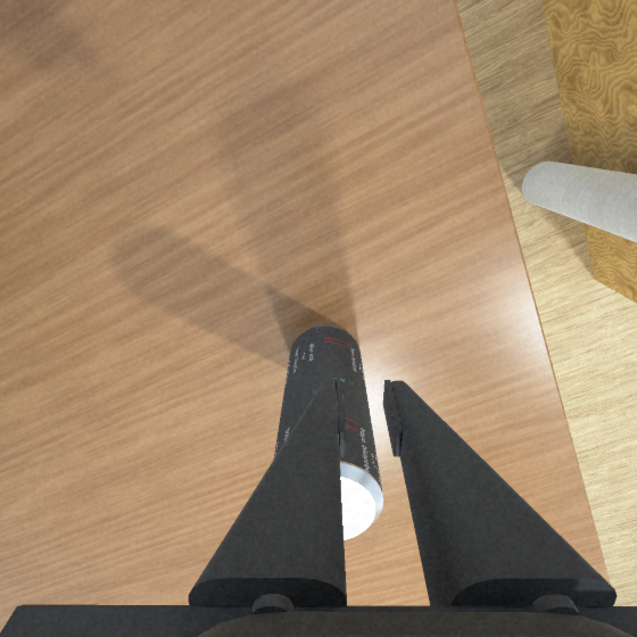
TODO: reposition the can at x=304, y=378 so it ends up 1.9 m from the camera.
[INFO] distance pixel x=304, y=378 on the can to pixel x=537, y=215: 0.863 m.
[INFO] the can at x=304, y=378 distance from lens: 0.225 m.
